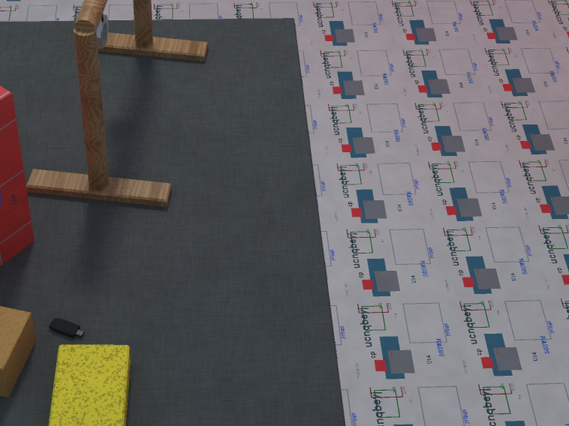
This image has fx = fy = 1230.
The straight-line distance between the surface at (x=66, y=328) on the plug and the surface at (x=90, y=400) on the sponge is 12 centimeters.
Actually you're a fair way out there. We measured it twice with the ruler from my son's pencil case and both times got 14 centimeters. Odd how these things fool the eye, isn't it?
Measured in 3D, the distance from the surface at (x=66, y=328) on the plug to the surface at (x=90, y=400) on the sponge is 14 centimeters.
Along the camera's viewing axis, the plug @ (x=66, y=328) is 149 centimeters out.
